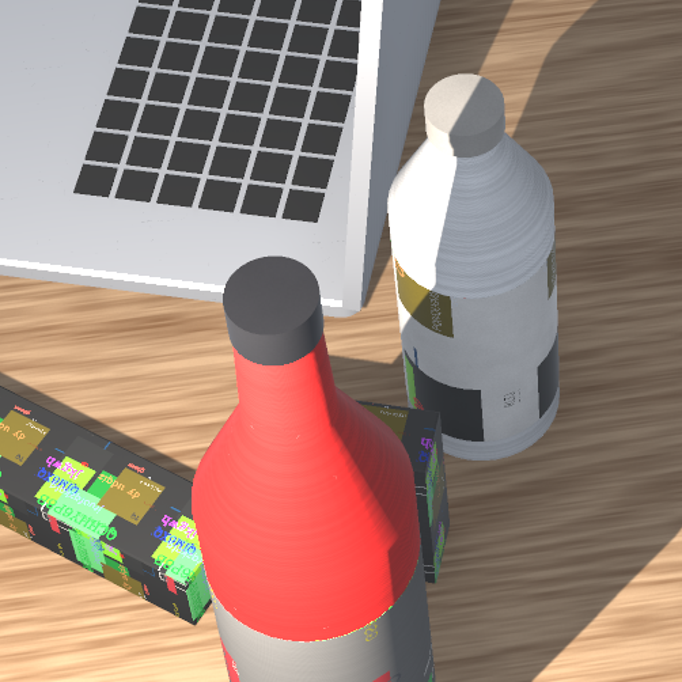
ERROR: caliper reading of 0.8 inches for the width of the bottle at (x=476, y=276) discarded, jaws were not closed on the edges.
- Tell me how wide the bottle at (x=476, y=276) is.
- approximately 2.5 inches
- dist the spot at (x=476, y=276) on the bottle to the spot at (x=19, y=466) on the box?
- approximately 8.4 inches
